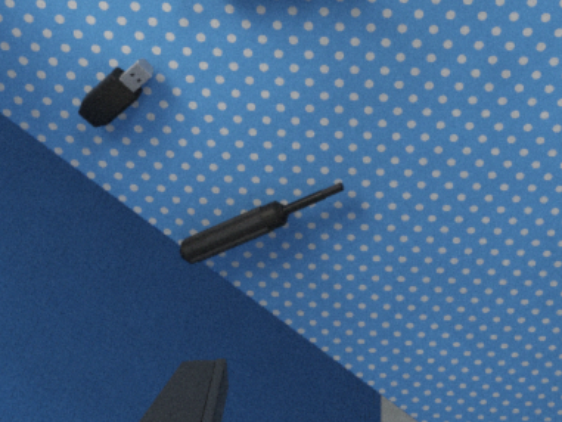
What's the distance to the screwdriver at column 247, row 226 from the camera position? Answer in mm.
384 millimeters

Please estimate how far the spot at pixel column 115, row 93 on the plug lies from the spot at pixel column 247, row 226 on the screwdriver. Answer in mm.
86 millimeters

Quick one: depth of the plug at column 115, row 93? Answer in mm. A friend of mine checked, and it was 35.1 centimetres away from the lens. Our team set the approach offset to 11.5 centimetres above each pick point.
351 millimeters

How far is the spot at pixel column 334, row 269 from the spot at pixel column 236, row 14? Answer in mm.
142 millimeters

